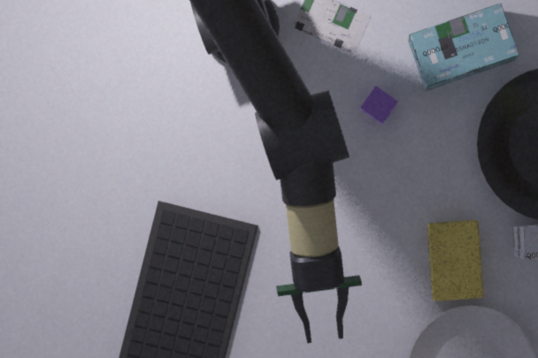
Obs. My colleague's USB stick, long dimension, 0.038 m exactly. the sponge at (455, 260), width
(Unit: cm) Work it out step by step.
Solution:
Distance from the camera ~ 202.7 cm
Opposite edges: (430, 262), (480, 258)
Span in the image = sqrt((480 - 430)**2 + (262 - 258)**2) = 50 px
Focal length ~ 1620 px
Physical span = distance from the camera * span in the image / focal length = 202.7 * 50 / 1620 = 6.3 cm
